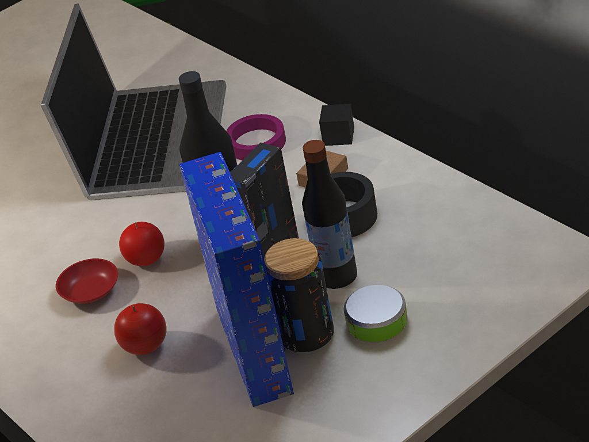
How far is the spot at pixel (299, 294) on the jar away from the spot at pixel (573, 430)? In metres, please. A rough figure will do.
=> 1.1 m
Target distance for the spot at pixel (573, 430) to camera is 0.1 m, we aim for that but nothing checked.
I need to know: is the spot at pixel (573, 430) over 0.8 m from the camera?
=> Yep
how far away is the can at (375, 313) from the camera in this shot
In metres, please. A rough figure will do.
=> 1.8 m
